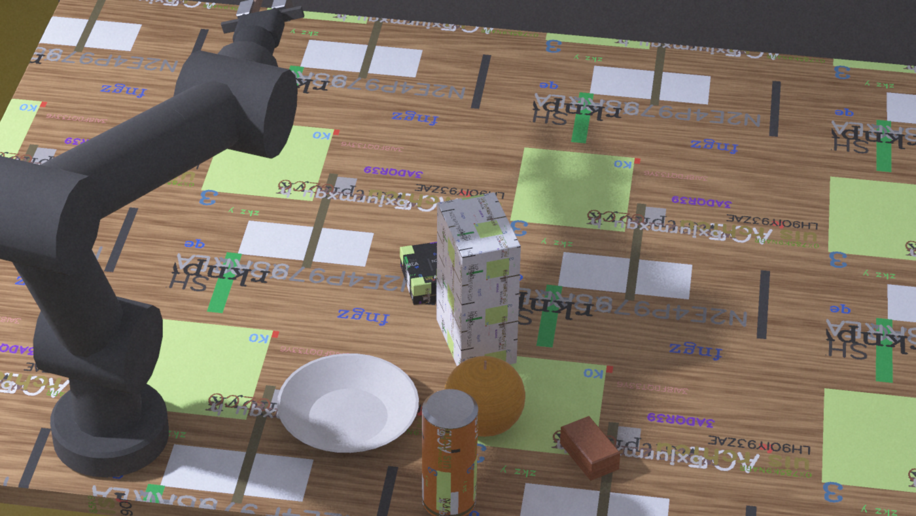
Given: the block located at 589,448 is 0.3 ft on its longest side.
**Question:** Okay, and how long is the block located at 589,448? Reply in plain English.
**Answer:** The overall length of the block located at 589,448 works out to 0.3 ft.

